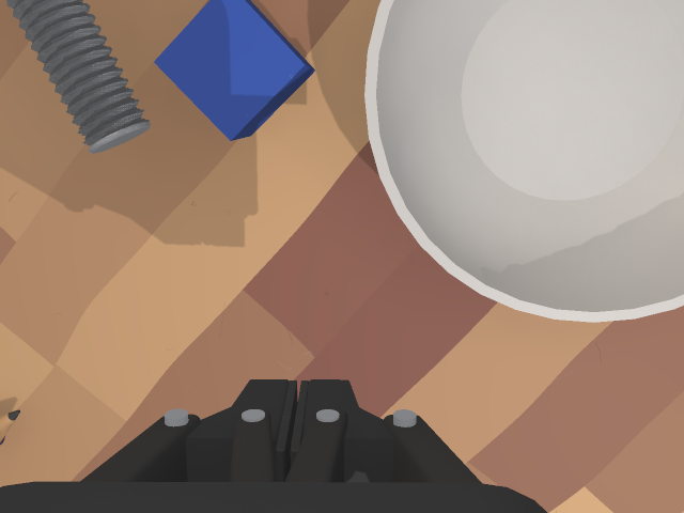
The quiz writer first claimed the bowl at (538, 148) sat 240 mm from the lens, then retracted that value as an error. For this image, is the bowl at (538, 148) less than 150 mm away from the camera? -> Nope
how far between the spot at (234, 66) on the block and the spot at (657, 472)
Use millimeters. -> 199 mm
